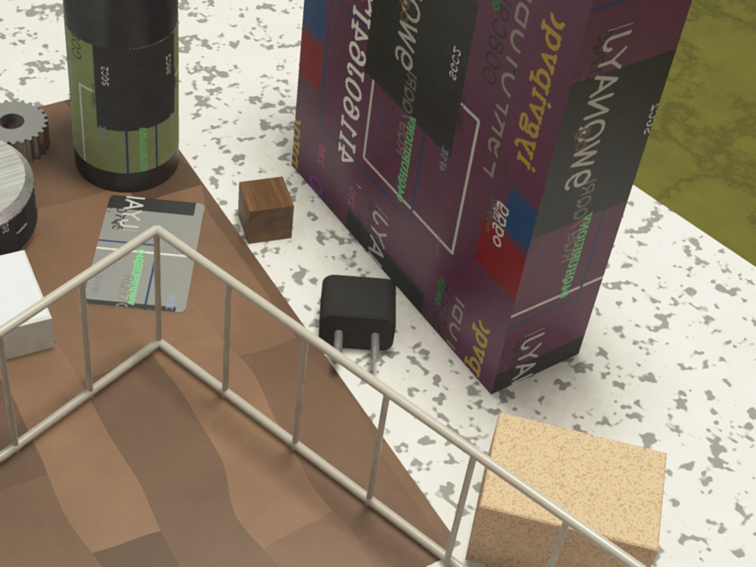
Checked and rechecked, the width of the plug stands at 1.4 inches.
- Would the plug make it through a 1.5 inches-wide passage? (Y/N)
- Y
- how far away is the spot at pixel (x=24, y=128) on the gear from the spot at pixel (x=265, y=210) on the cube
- 5.6 inches
